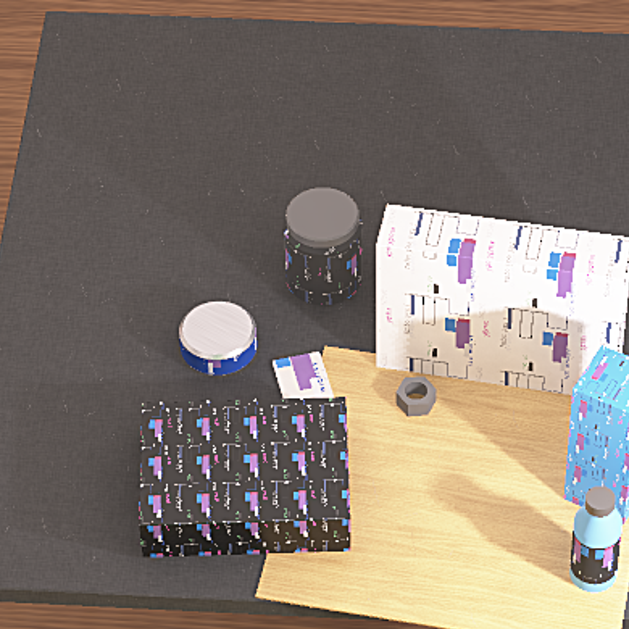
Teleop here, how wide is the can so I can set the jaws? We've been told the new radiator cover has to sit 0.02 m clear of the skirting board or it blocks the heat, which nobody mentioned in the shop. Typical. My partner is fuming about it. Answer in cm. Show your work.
Distance ≈ 306.6 cm
Opposite edges: (179, 338), (255, 338)
Span in pixels = 255 − 179 = 76 px
Focal length ≈ 2790 px
Physical span = distance × span in pixels / focal length = 306.6 × 76 / 2790 = 8.4 cm
